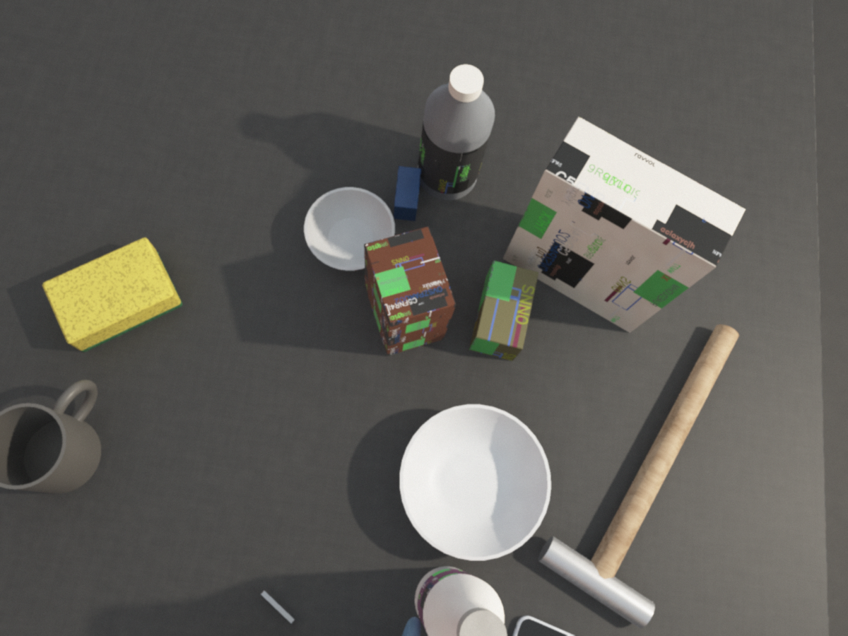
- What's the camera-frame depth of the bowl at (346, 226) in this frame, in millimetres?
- Roughly 759 mm
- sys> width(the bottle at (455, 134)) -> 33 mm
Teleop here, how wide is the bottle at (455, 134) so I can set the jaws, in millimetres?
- 33 mm
